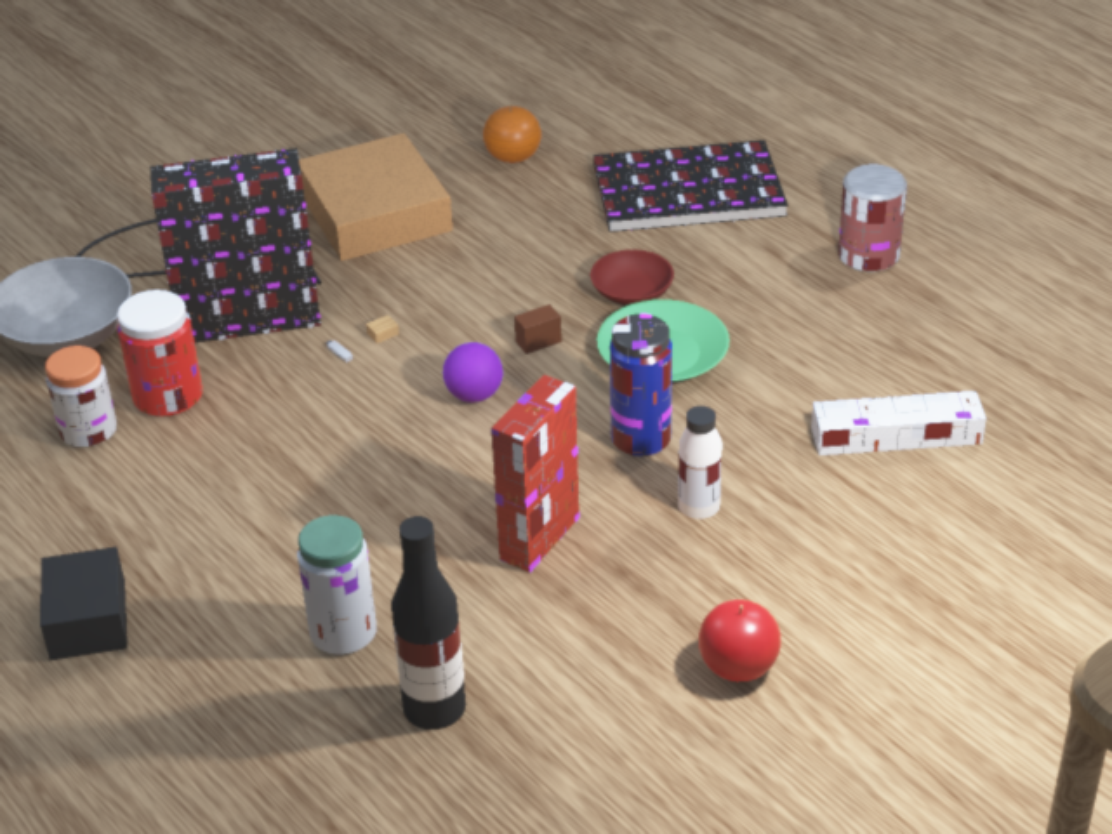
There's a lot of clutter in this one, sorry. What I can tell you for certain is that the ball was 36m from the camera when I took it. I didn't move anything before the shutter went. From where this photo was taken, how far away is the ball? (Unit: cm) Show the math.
36m can't be right, so I'll go by the picture.
True size: about 6.3 cm
Opposite edges: (443, 372), (501, 372)
Apparent size = 501 - 443 = 58 px
Focal length: about 2010 px
Distance from the camera = focal length * true size / apparent size = 2010 * 6.3 / 58 = 218.3 cm
